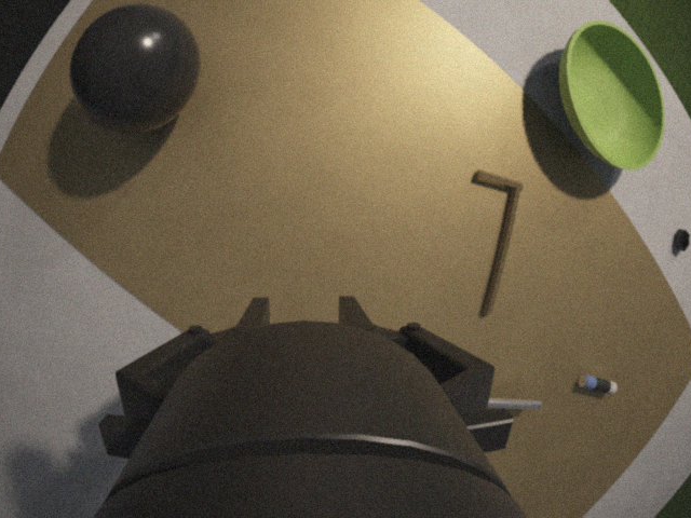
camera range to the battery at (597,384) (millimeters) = 242
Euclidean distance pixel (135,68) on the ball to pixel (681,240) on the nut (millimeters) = 393
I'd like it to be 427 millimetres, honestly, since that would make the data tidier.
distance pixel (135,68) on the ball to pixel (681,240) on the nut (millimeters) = 393
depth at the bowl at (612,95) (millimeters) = 211
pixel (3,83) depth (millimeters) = 305
